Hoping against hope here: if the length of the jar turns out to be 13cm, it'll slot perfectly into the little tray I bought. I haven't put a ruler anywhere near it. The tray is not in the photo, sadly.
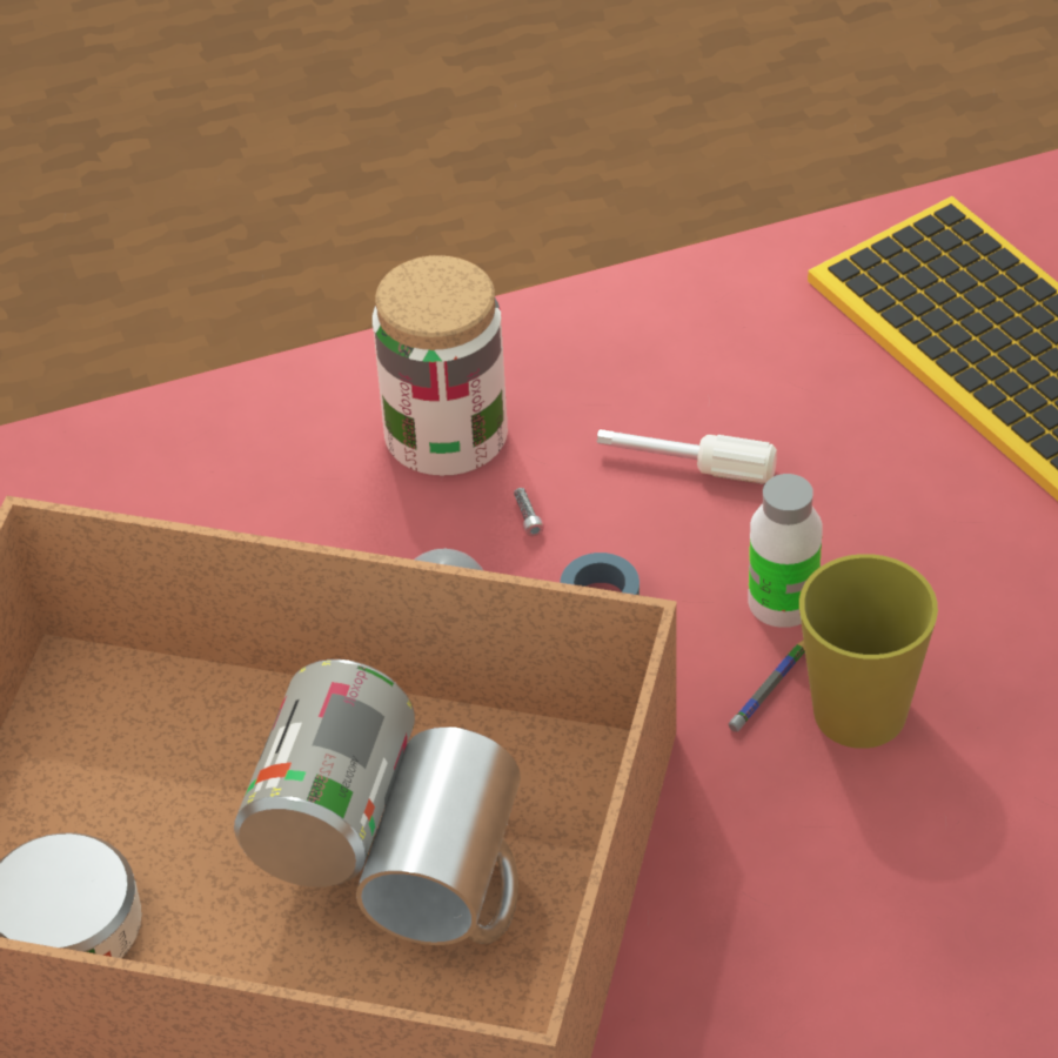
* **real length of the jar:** 14cm
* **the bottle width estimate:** 4cm
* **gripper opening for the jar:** 8cm
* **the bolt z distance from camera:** 184cm
